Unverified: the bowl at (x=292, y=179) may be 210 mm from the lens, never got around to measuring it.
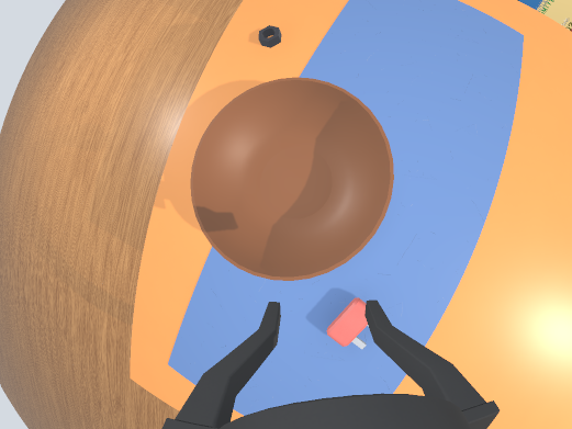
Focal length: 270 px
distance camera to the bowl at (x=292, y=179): 261 mm
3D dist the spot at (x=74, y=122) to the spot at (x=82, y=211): 702 mm
